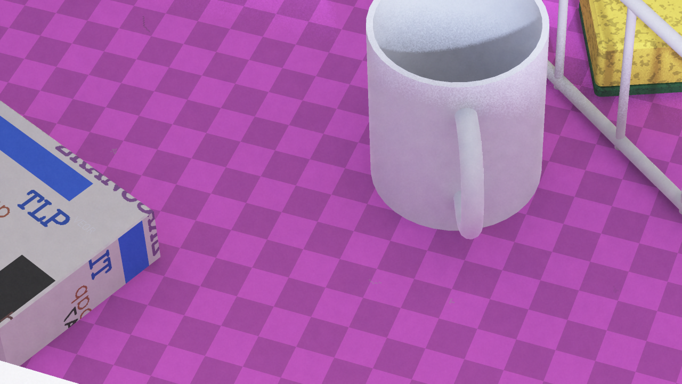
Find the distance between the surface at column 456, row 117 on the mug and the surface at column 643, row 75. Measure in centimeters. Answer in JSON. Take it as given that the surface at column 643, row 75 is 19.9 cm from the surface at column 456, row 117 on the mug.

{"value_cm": 19.9}

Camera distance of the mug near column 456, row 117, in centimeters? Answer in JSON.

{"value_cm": 122}

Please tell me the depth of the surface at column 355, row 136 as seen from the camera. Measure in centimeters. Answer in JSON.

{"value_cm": 136.2}

